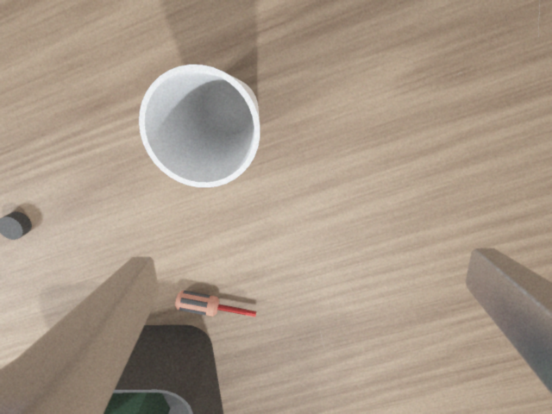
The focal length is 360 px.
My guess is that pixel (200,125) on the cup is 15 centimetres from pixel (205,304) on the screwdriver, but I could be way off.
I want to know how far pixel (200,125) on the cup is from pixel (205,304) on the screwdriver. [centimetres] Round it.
18
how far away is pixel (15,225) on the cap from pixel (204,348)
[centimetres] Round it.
22
